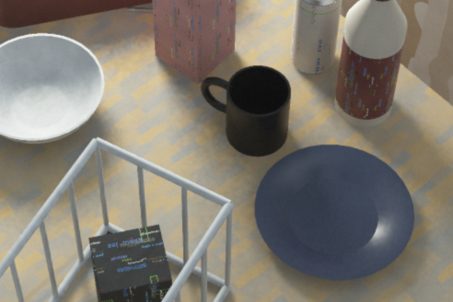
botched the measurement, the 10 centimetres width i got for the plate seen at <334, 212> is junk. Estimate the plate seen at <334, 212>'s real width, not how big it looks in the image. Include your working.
Depth: about 139.4 cm
Edge pixels: (254, 212), (413, 212)
Size in the image = 413 - 254 = 159 px
Focal length: about 1270 px
Actual size = depth * size in the image / focal length = 139.4 * 159 / 1270 = 17.5 cm
